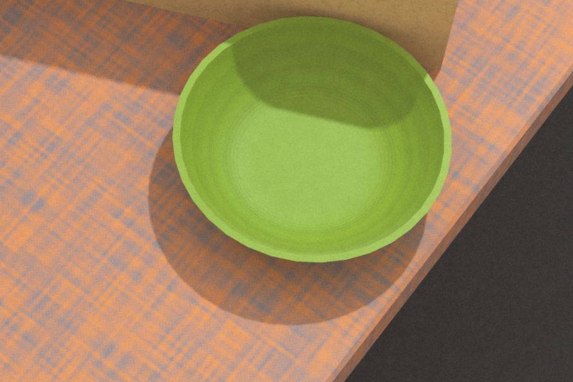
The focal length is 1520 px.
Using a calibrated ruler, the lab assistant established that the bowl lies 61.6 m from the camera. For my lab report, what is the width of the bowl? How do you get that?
61.6 m can't be right, so I'll go by the picture.
Depth ≈ 61.6 cm
Opposite edges: (172, 139), (451, 139)
Size in pixels = 451 - 172 = 279 px
True size = depth · size in pixels / focal length = 61.6 · 279 / 1520 = 11.3 cm
